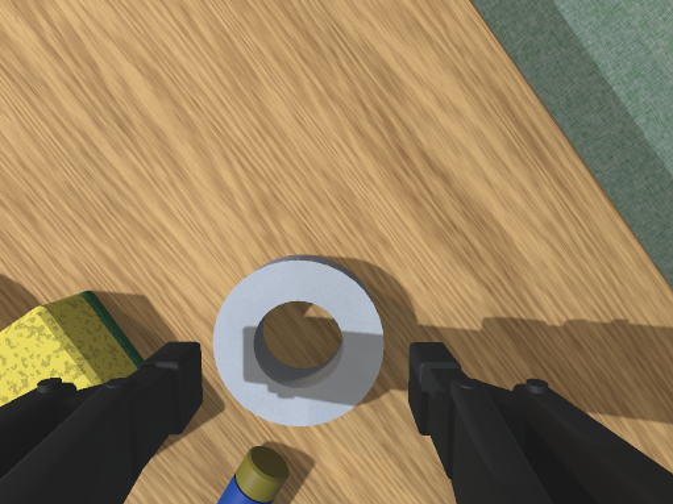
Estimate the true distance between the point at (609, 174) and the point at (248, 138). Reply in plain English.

roughly 966 mm

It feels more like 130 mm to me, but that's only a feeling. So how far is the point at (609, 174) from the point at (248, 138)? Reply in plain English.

~966 mm

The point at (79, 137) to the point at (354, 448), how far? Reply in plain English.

approx 164 mm

